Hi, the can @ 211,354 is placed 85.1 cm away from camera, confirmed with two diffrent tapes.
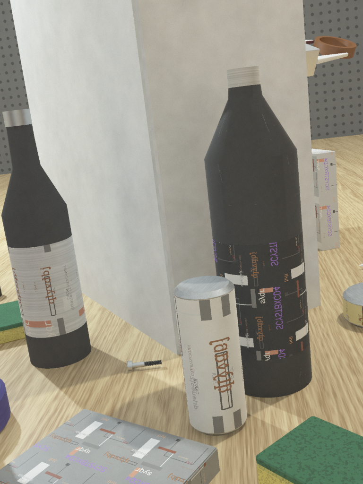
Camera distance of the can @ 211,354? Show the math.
Distance from the camera = 85.1 cm, as given
No estimate is needed, so the answer is 85.1 cm.
